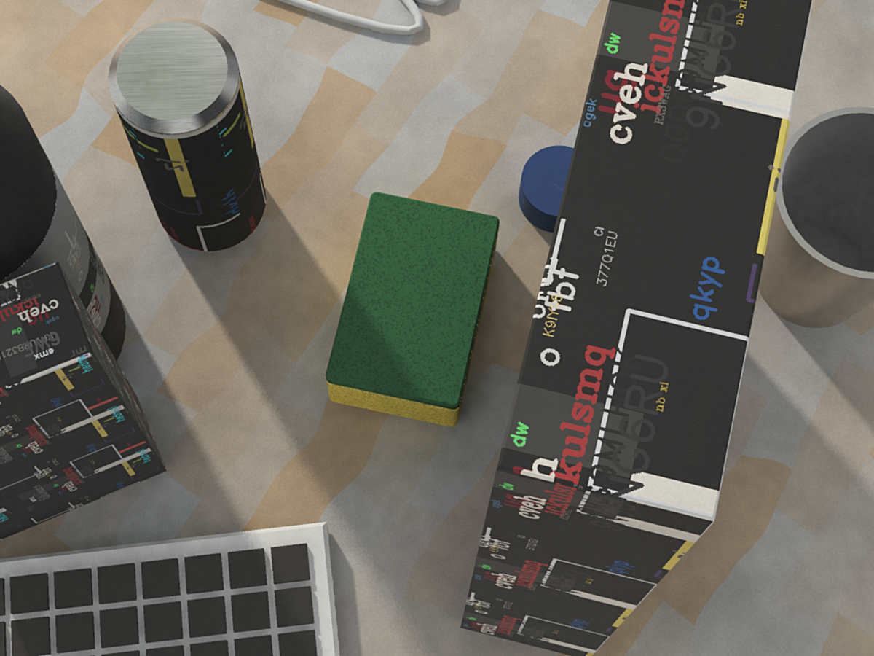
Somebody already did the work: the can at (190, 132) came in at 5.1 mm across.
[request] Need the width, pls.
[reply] I think there's been a mix-up: it looks like 5.1 cm, not 5.1 mm.
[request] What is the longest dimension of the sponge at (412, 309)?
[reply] About 9.9 cm.
